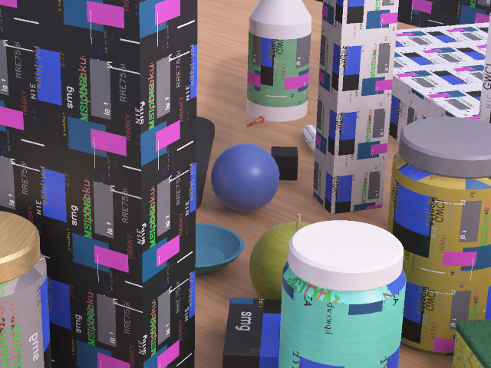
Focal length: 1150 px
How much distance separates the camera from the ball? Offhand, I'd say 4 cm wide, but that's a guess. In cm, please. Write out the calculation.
Physical size ≈ 5.5 cm
Edge pixels: (211, 177), (278, 177)
Size in pixels = 278 − 211 = 67 px
Depth = focal length × physical size ÷ size in pixels = 1150 × 5.5 ÷ 67 = 94.4 cm
